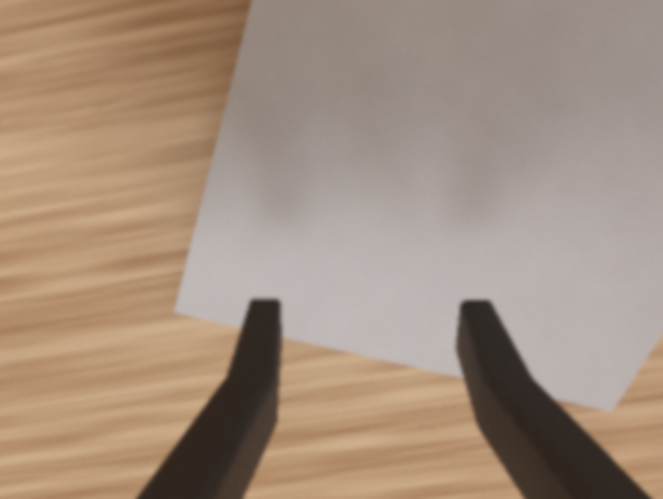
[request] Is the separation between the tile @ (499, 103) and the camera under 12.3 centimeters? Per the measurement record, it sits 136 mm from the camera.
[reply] No
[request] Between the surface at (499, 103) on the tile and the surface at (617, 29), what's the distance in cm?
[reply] 2.4 centimeters
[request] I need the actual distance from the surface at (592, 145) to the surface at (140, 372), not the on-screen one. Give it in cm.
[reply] 11.1 centimeters
